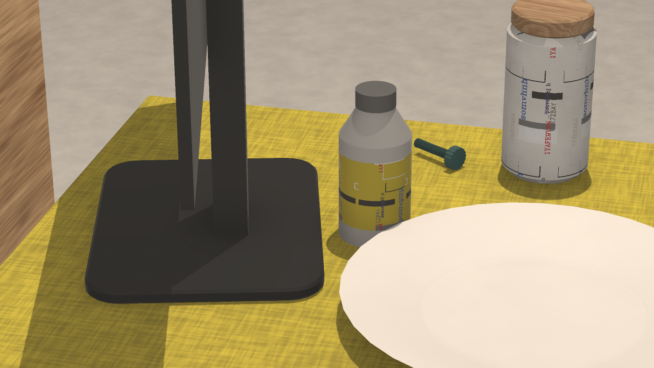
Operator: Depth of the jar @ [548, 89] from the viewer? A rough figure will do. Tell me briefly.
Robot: In camera coordinates, the jar @ [548, 89] has a depth of 134 centimeters.
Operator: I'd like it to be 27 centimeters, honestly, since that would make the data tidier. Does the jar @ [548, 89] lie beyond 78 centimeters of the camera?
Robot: Yes.
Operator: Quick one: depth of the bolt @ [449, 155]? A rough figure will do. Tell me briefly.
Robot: The z-distance from the camera to the bolt @ [449, 155] is 140 centimeters.
